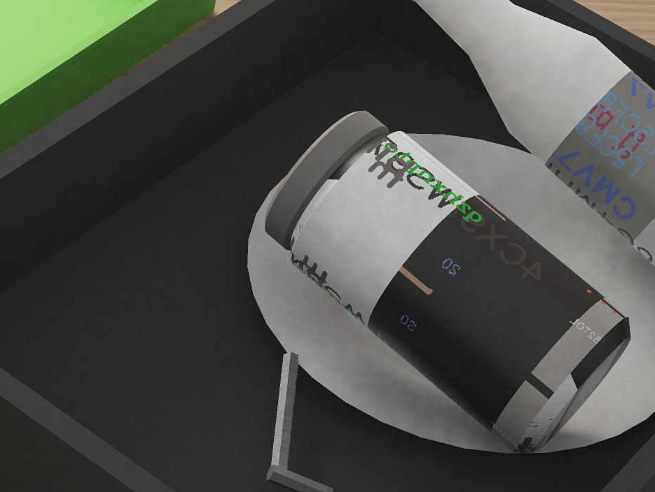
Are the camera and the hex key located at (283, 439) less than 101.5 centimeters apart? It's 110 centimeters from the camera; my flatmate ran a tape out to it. nope
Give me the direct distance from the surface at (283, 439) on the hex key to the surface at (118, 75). approximately 32.6 centimeters
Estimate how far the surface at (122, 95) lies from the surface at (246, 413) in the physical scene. approximately 18.7 centimeters
